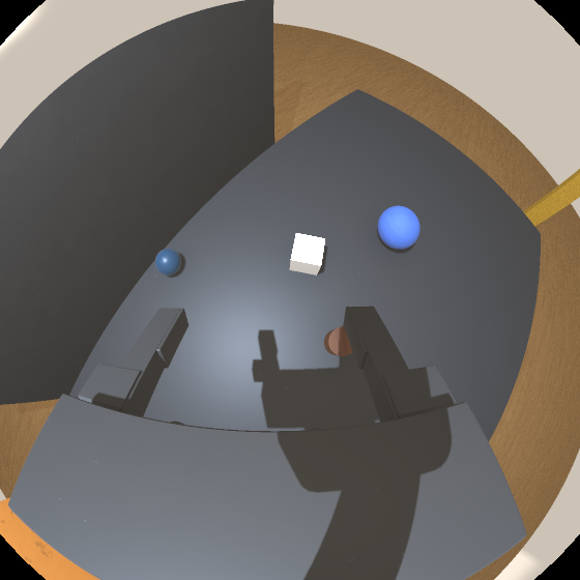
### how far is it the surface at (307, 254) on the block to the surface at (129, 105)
approx. 519 mm

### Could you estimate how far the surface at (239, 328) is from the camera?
approx. 312 mm

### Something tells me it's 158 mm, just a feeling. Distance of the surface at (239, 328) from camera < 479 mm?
yes

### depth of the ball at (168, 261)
approx. 294 mm

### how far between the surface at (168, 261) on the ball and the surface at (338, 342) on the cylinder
approx. 250 mm

